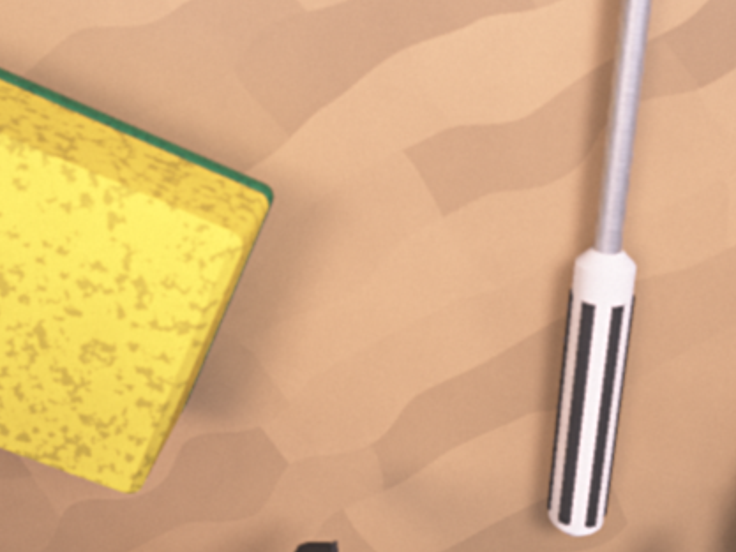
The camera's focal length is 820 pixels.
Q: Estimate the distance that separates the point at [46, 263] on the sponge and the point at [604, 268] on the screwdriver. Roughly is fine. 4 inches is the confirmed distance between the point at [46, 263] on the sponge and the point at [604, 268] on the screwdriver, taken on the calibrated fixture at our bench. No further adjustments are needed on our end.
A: 4 inches.
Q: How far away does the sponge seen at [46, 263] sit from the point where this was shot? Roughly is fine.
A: 6 inches.
